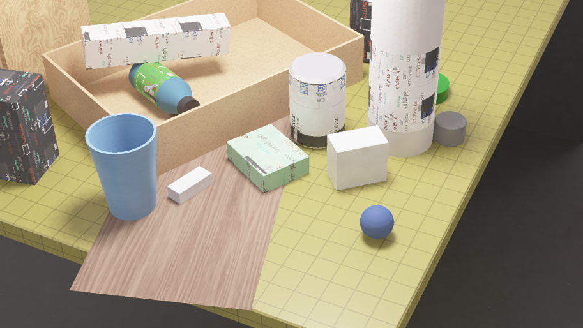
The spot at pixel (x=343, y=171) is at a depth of 109 cm.
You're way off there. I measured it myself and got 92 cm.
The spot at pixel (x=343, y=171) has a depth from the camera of 92 cm.
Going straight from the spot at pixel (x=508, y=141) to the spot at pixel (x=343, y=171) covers 144 cm.
